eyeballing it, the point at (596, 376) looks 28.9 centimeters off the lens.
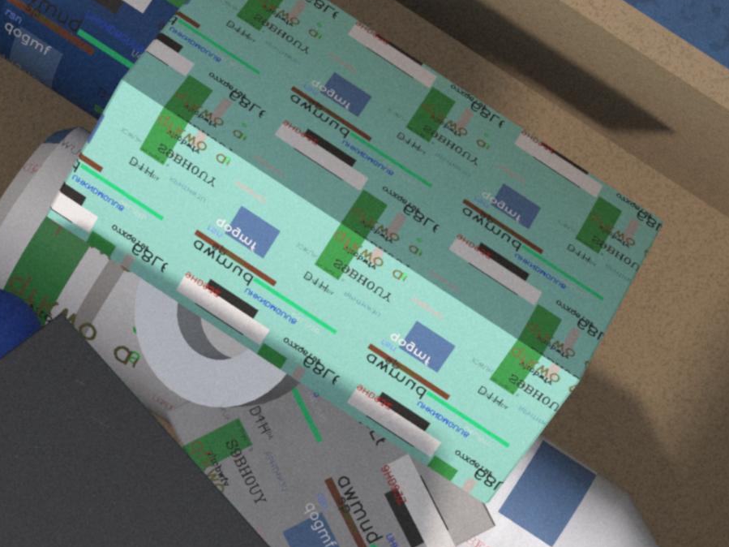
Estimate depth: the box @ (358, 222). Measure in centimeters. 106.5
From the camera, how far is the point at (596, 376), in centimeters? 127.6
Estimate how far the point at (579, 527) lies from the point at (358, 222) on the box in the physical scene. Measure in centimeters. 20.4
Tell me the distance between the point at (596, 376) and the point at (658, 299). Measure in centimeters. 3.7
